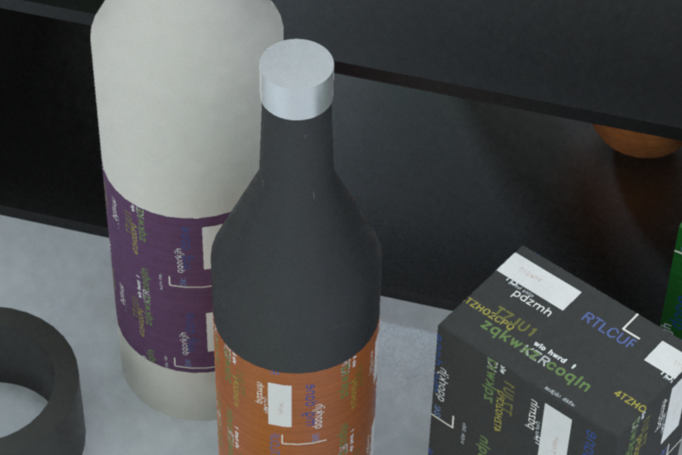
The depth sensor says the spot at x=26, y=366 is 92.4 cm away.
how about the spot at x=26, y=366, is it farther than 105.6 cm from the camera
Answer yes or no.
No.
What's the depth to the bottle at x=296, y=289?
75.7 cm.
